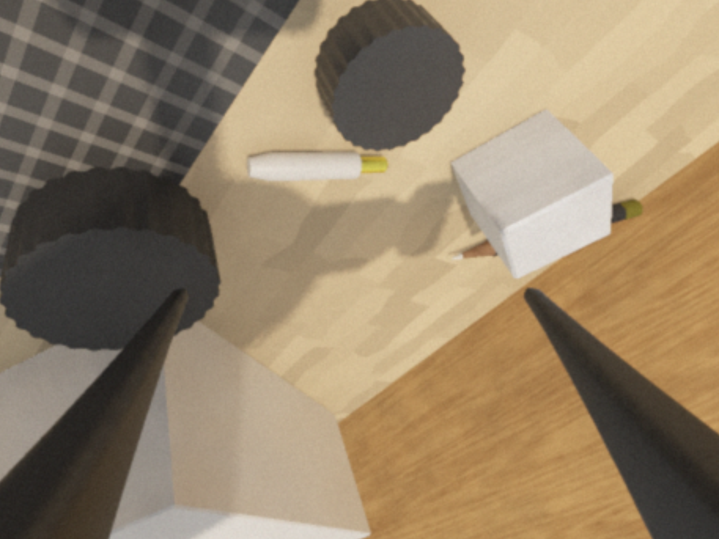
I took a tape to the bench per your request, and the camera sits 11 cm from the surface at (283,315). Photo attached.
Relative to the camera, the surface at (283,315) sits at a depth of 11 cm.
